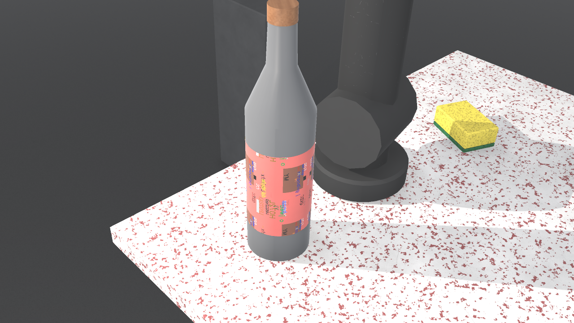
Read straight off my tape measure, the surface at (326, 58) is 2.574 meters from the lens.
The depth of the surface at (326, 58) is 2.574 meters.
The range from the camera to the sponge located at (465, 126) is 0.726 meters.
